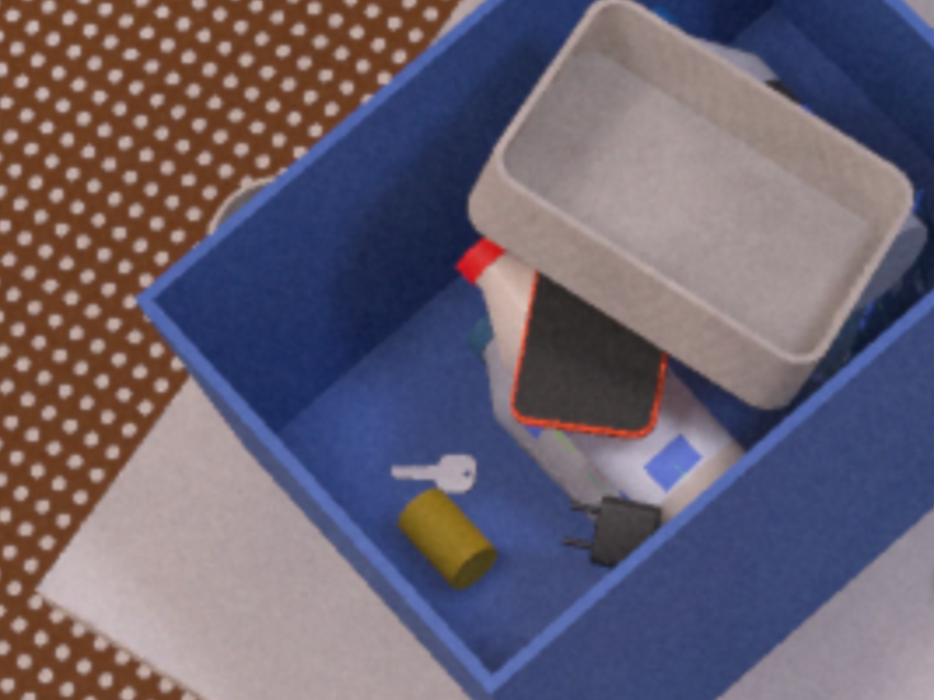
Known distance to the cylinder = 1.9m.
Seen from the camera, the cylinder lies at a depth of 1.9m.
